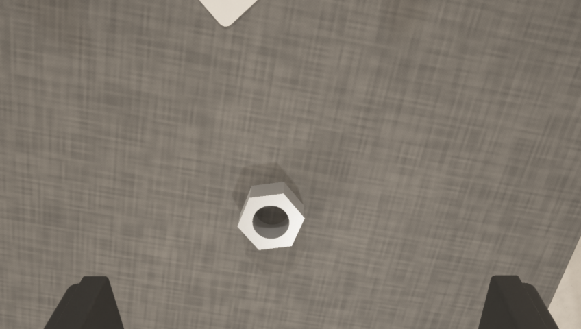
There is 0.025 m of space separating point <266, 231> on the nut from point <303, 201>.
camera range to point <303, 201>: 0.248 m
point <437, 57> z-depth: 0.221 m
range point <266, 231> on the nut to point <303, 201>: 0.025 m
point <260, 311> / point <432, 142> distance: 0.137 m
